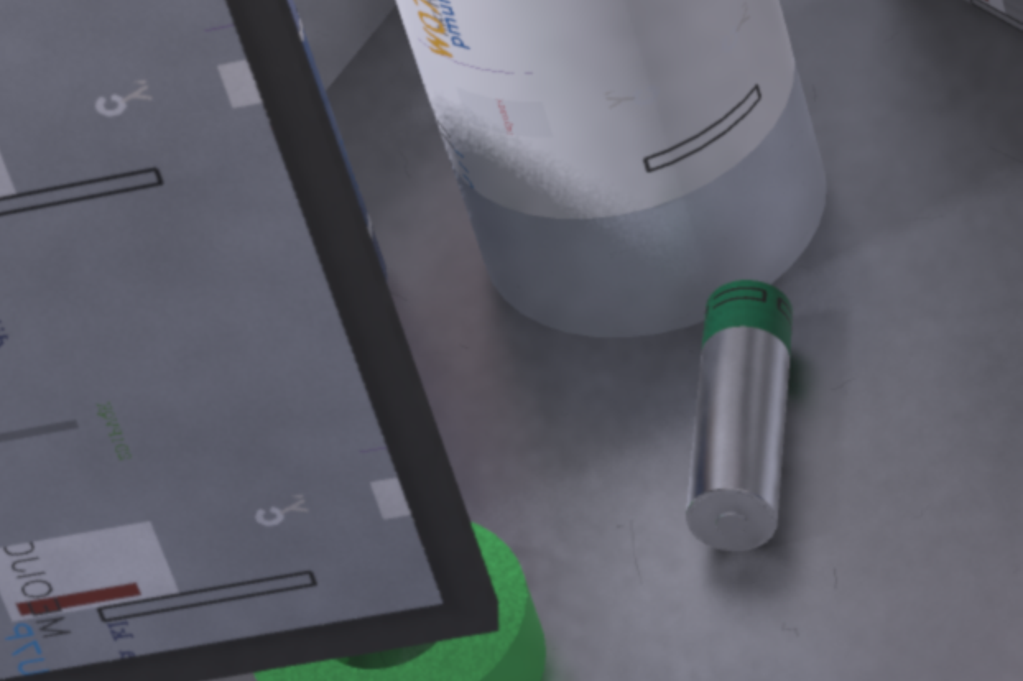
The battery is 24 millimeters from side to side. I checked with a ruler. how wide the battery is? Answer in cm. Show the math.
True size ~ 2.4 cm (given)
Answer: 2.4 cm
